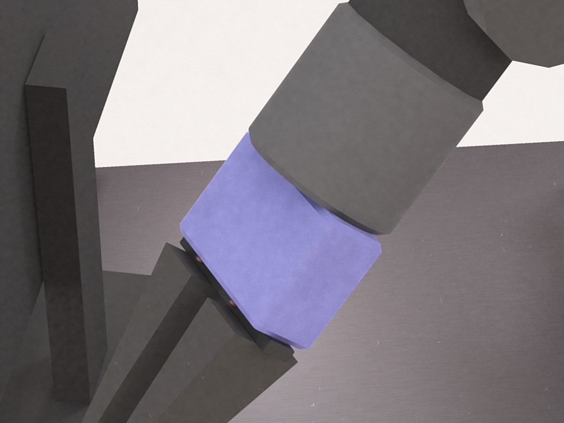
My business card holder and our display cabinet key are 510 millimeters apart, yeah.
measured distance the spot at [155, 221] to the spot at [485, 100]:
1210 millimeters
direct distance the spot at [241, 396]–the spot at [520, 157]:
789 millimeters
